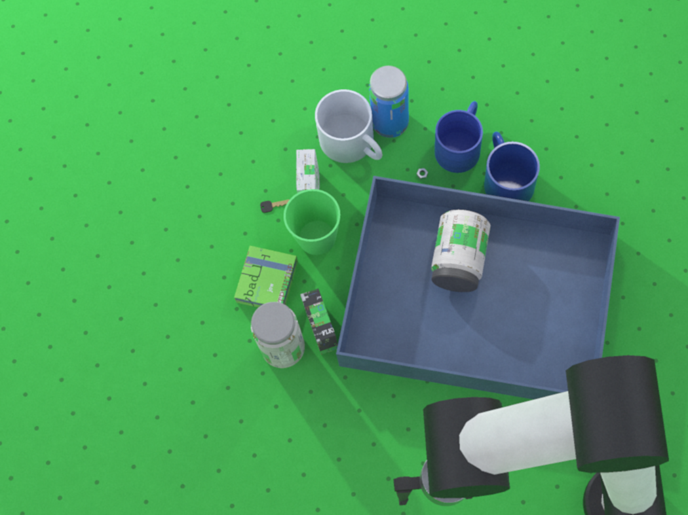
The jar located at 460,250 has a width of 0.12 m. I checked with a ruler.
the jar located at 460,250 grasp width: 0.12 m
